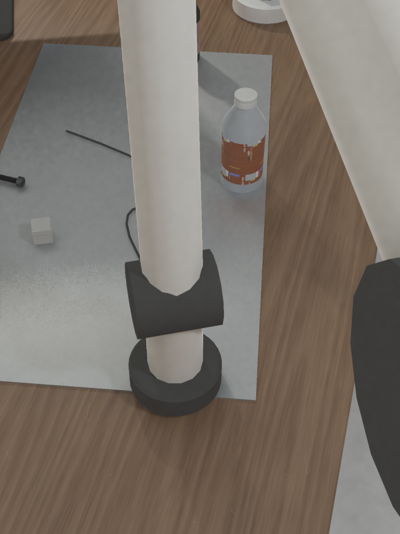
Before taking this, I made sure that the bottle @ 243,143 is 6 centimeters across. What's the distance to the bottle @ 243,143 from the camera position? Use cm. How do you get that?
True size = 6.0 cm (as stated)
Edges: (222, 139), (264, 141)
Size in the image = √((264 − 222)² + (141 − 139)²) = 42 px
Focal length ≈ 840 px
Distance = focal length × true size / size in the image = 840 × 6.0 / 42 = 120.0 cm
